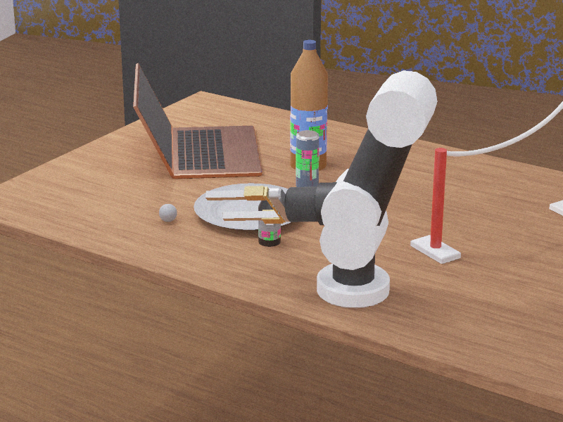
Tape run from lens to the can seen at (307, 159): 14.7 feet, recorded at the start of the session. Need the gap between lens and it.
14.7 feet.
